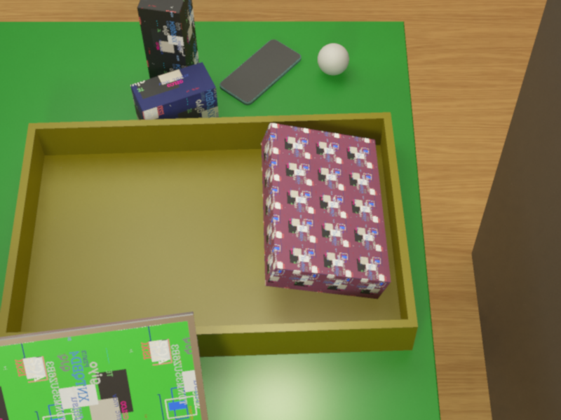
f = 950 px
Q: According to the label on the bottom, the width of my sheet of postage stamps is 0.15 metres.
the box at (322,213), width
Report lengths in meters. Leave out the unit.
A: 0.19
